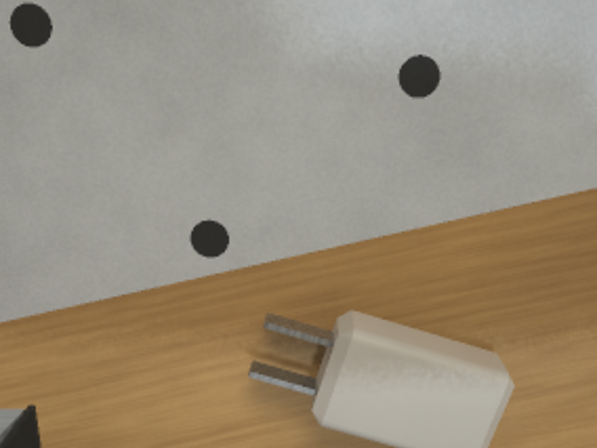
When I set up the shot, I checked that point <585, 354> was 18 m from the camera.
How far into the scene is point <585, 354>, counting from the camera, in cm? It looks closer to 17.6 cm, so I'd double-check that 18 m.
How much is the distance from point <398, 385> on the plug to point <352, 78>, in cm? 6.8 cm
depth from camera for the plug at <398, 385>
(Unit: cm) 16.2 cm
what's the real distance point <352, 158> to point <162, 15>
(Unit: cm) 5.1 cm
